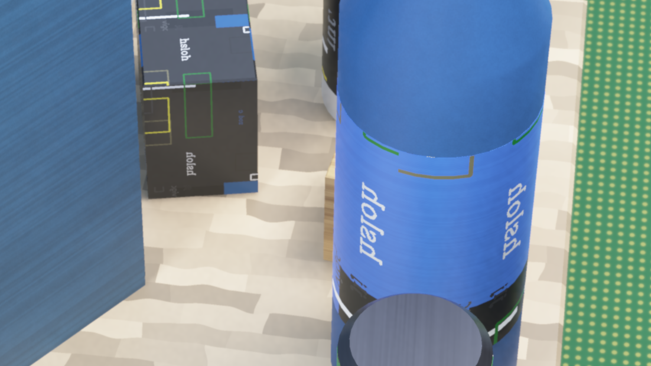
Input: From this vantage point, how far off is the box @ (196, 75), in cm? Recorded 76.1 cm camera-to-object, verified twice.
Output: 76.1 cm
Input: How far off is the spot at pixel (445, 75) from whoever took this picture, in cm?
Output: 63.3 cm
